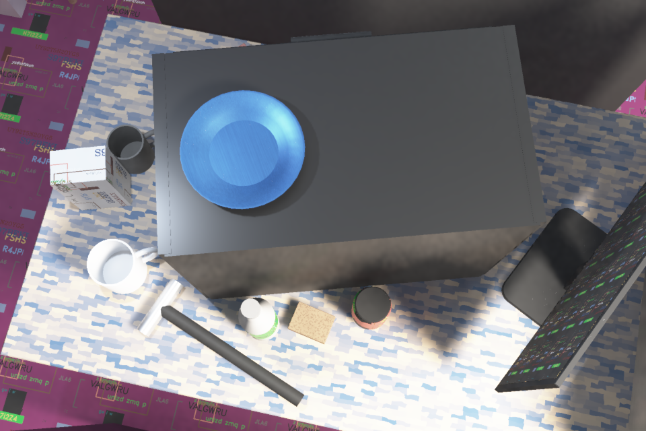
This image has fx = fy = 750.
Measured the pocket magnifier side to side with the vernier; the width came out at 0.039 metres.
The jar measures 0.06 metres across.
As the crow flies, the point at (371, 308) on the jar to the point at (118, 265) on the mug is 0.49 metres.
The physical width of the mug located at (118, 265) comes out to 0.11 metres.
